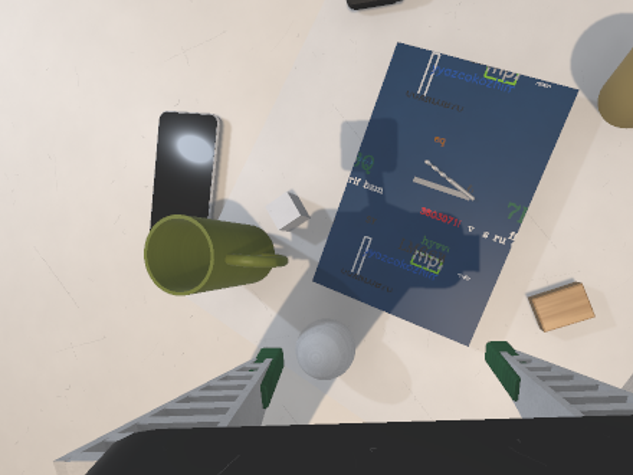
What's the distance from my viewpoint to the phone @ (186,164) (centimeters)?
40.2
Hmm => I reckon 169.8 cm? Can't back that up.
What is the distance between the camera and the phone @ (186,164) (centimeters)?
40.2
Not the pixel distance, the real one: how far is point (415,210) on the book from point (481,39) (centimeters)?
16.9
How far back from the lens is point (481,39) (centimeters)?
30.7
